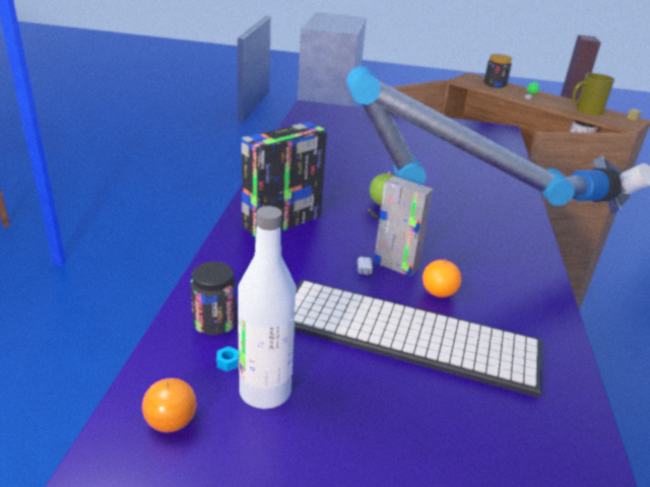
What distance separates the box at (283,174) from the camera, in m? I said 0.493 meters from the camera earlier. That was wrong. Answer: Approx. 1.194 meters.
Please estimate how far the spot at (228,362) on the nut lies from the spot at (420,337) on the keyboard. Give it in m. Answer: Approx. 0.317 meters.
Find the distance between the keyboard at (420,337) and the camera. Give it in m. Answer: Approx. 0.976 meters.
